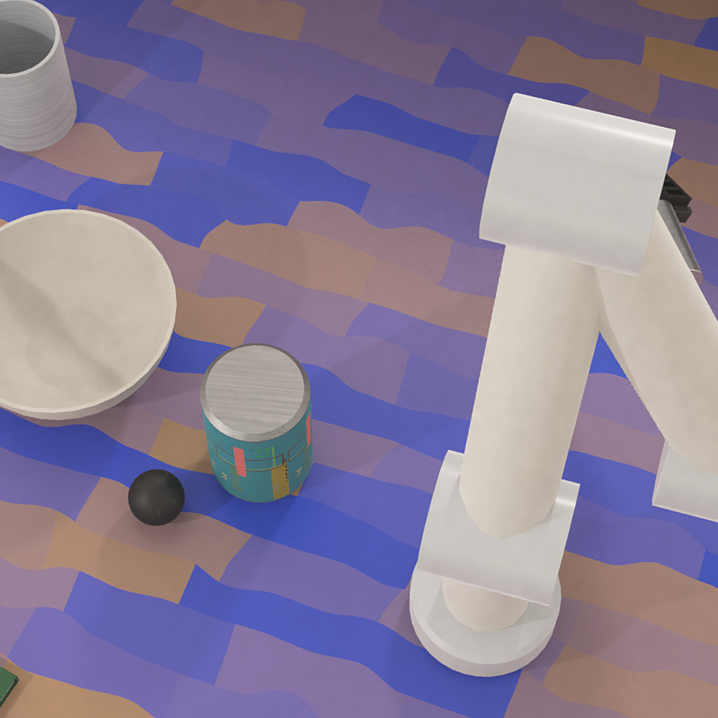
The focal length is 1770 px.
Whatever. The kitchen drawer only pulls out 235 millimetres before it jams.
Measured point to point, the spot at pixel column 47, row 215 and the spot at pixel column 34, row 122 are 109 millimetres apart.
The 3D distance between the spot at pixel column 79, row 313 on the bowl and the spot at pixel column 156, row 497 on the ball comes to 182 millimetres.
